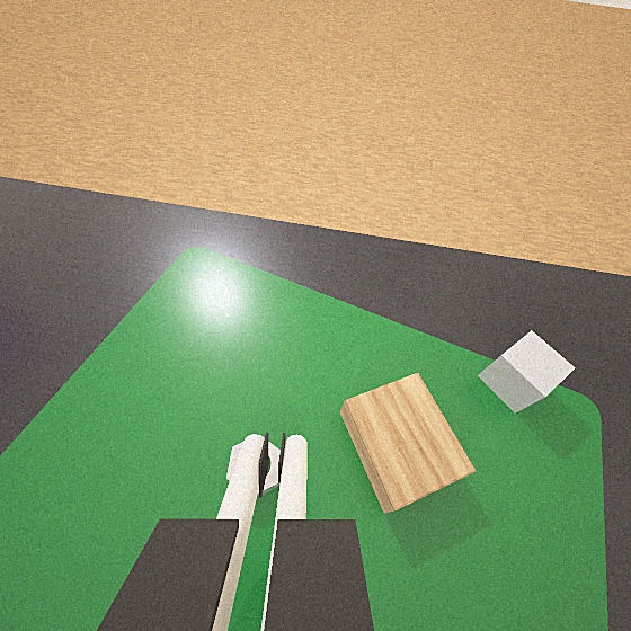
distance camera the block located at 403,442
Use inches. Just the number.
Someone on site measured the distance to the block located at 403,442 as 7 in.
7
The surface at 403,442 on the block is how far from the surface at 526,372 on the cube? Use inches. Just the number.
3
